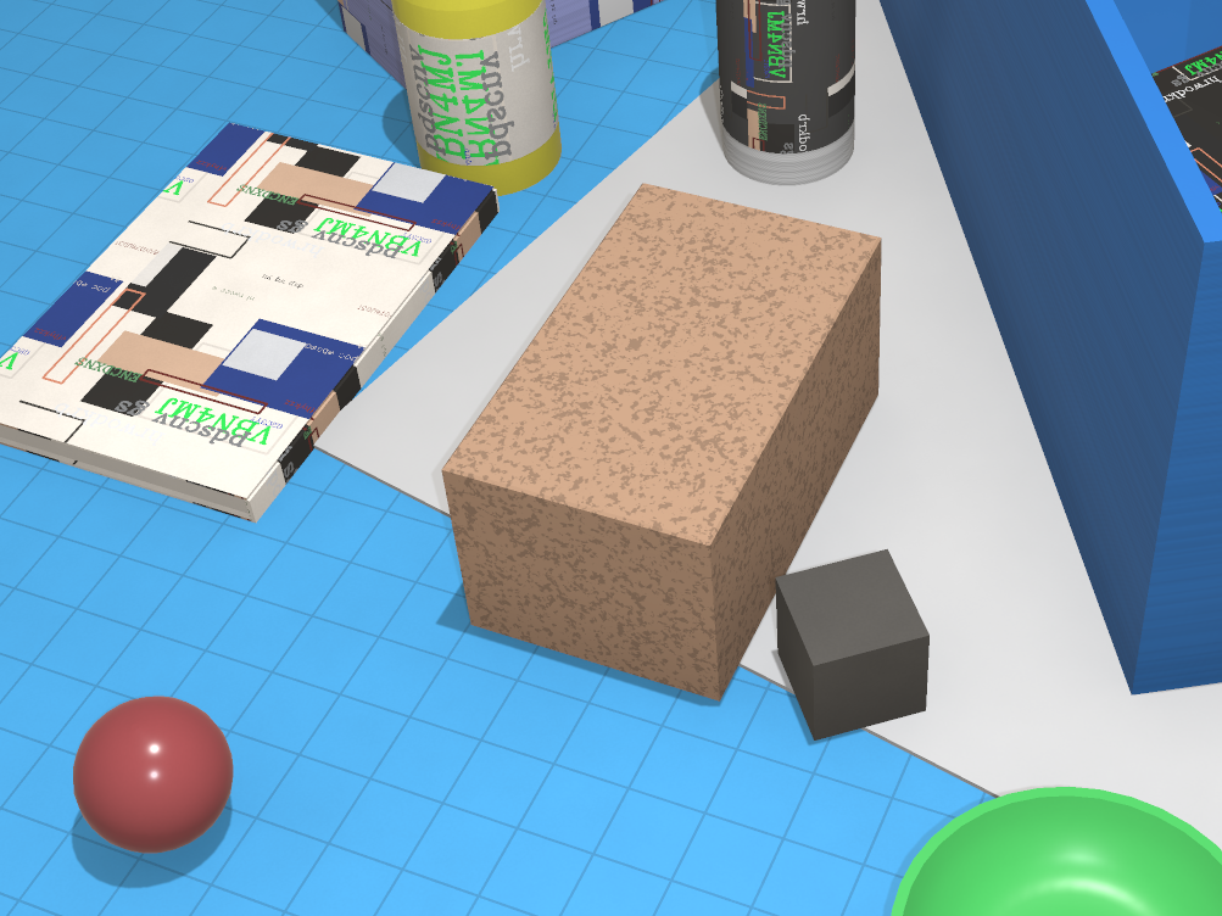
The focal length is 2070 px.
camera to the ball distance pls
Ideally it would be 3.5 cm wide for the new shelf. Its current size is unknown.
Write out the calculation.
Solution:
True span ≈ 4.2 cm
Edge pixels: (96, 831), (209, 718)
Apparent span = √((209 − 96)² + (831 − 718)²) = 160 px
Distance from the camera = focal length × true span ÷ apparent span = 2070 × 4.2 ÷ 160 = 54.3 cm
